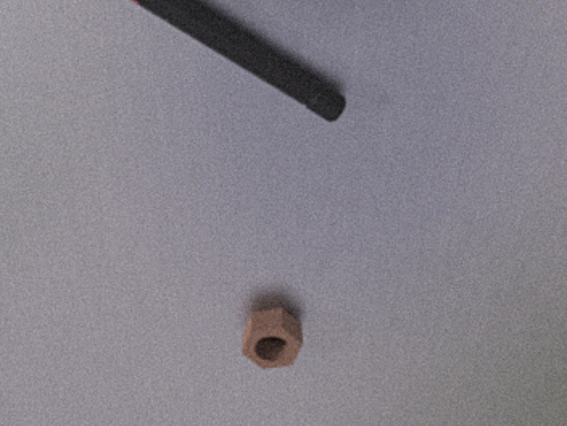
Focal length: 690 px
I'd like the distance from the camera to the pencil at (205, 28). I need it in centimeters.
17.9cm
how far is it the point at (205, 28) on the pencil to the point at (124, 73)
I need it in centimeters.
3cm
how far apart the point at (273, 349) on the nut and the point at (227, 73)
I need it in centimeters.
10.6cm
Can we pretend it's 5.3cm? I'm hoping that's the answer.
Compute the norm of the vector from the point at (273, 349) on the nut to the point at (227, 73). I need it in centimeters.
10.6cm
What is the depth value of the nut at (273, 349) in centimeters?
25cm
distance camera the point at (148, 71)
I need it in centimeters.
19.4cm
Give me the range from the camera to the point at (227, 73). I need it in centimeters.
19.4cm
